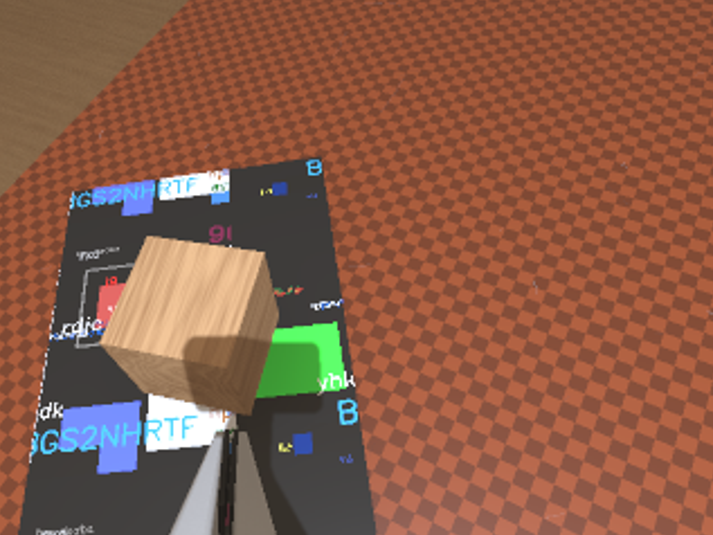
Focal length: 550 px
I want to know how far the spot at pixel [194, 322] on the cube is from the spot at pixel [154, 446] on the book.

7.7 centimetres.

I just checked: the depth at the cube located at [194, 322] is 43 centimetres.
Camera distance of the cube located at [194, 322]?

43 centimetres.

